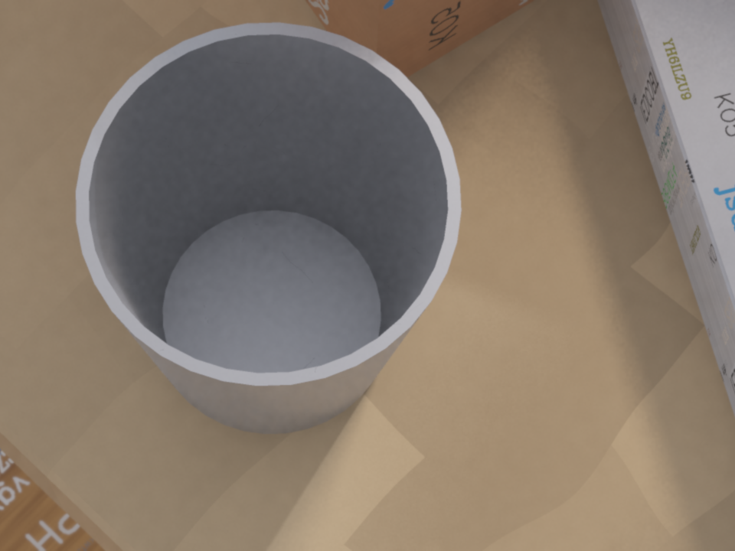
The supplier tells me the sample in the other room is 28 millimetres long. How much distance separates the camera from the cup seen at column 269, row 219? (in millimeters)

797 millimetres.

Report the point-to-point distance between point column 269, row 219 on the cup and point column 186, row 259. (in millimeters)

24 millimetres.

